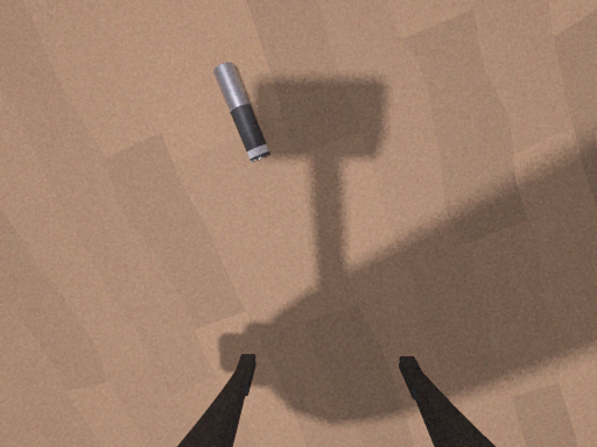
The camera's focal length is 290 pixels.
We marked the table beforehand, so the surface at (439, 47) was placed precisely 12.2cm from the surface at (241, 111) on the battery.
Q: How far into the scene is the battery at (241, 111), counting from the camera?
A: 16.7cm
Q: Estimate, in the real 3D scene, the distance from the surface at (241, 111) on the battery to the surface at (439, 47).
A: 12.2cm
